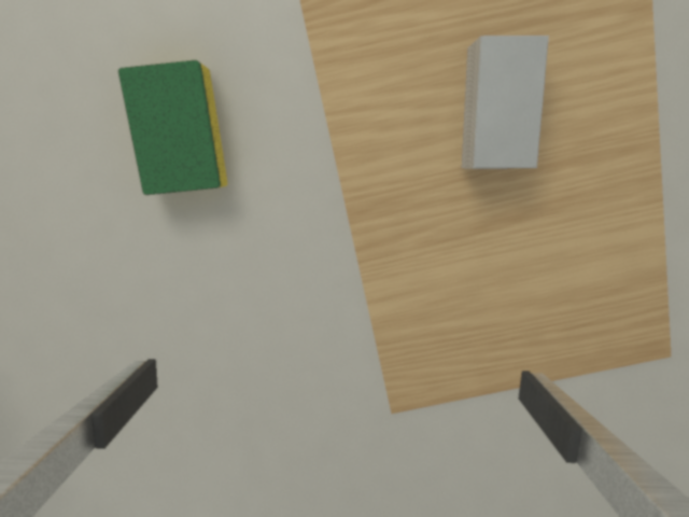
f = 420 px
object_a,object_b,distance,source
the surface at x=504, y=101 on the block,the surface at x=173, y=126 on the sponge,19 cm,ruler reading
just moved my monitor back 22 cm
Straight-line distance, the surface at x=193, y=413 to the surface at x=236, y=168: 18.1 cm.
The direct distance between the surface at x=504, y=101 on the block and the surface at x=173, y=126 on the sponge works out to 19 cm.
